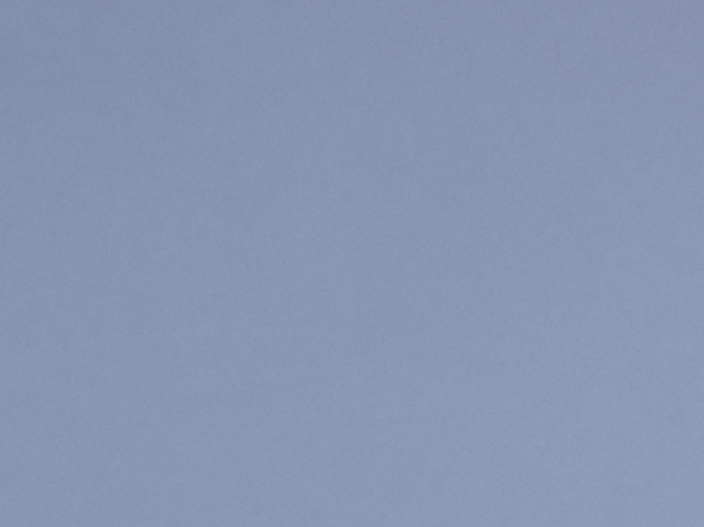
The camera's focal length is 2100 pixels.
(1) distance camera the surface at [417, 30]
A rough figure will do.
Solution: Roughly 0.35 m from the viewpoint.
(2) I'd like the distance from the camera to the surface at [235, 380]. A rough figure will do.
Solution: That's 0.29 m.
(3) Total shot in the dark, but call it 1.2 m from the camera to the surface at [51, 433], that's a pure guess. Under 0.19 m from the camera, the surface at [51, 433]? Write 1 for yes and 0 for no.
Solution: 0
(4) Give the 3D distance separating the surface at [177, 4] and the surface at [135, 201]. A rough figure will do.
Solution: roughly 0.05 m
